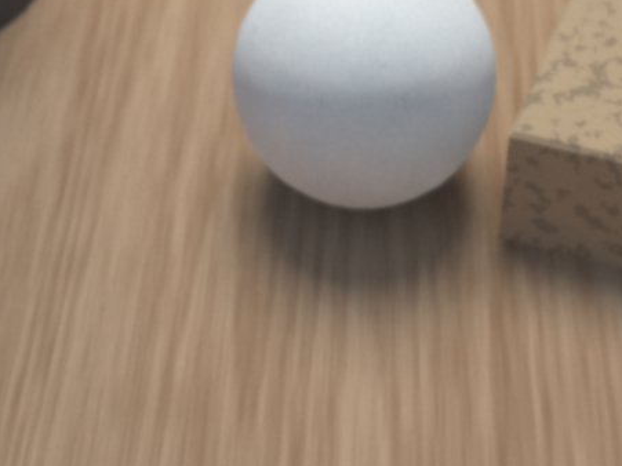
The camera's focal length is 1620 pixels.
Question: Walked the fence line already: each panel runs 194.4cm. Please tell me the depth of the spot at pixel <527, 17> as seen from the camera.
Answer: Approximately 30.9cm.

